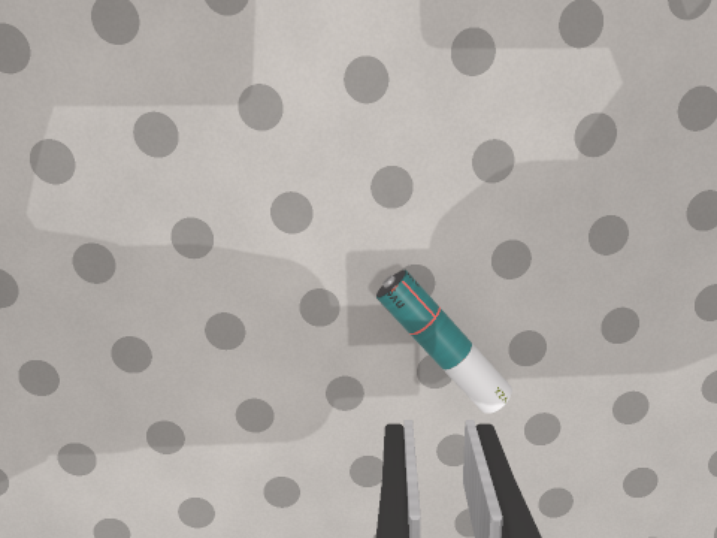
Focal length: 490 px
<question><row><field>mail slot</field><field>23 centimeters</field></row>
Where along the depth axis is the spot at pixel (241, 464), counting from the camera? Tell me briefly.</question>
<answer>Estimated at 14.4 centimeters.</answer>
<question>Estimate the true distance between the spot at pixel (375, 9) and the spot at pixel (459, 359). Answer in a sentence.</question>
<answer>My estimate is 8.6 centimeters.</answer>
